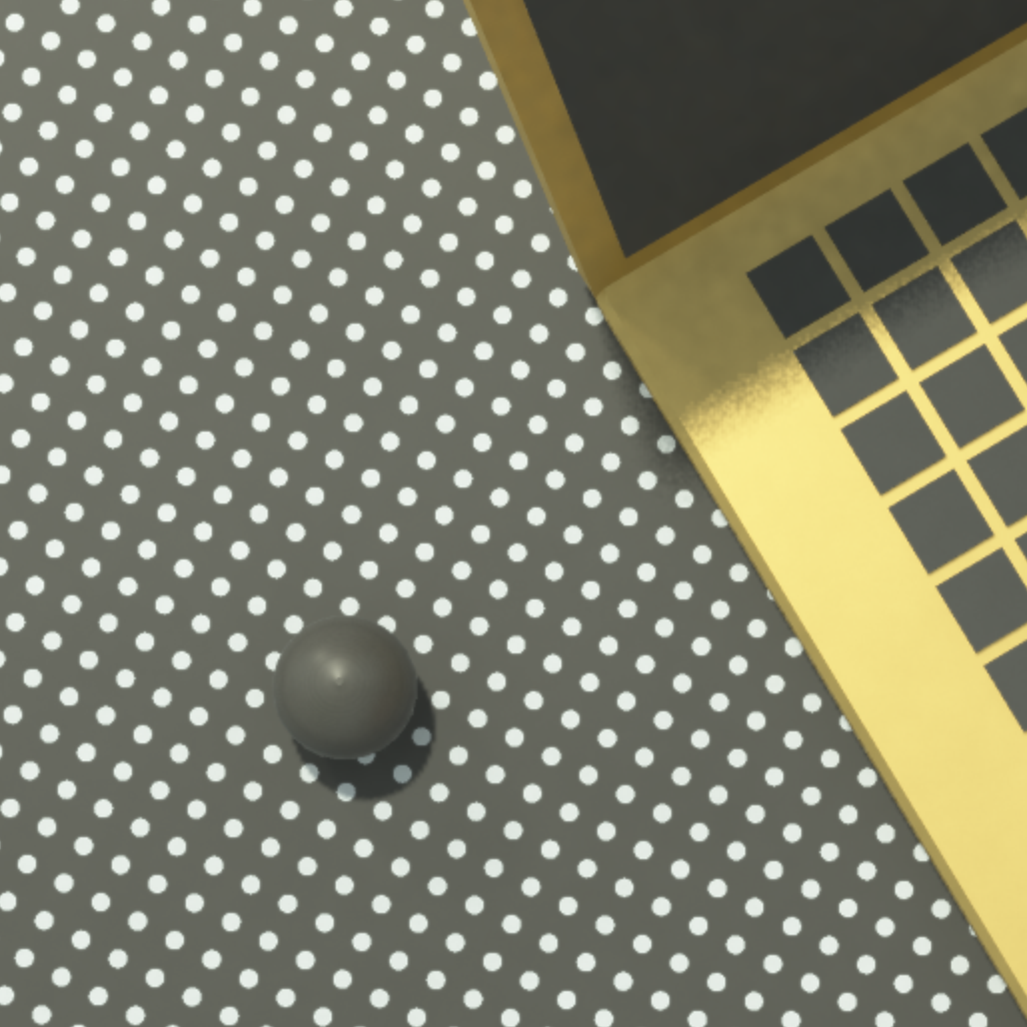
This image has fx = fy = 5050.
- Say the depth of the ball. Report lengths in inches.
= 40.1
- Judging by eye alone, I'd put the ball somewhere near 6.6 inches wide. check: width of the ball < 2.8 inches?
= Yep
